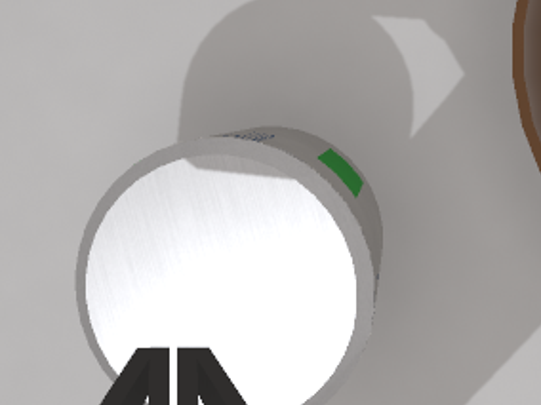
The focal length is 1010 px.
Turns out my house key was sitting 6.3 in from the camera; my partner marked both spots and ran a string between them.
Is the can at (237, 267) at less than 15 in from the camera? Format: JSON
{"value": true}
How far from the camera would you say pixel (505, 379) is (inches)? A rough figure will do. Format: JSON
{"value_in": 14}
